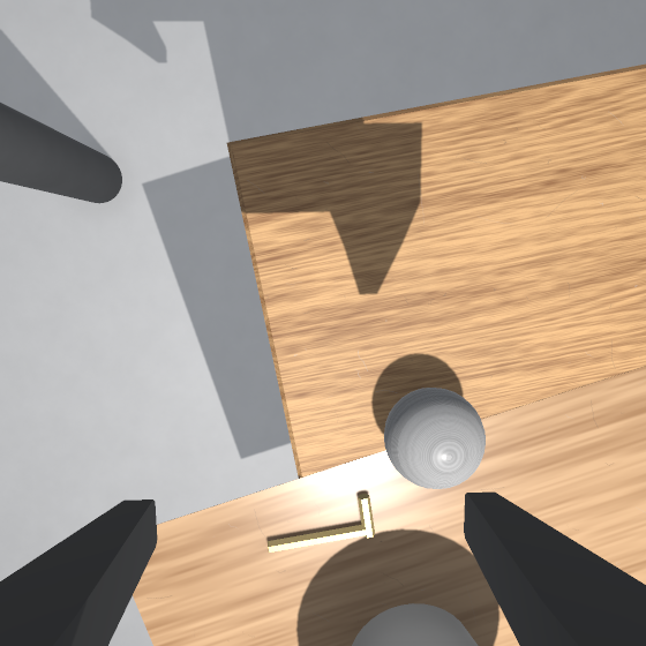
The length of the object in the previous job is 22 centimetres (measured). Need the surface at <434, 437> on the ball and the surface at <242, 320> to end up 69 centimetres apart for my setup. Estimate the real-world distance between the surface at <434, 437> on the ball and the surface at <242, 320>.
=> 82.9 centimetres
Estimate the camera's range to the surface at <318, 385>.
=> 21.8 centimetres
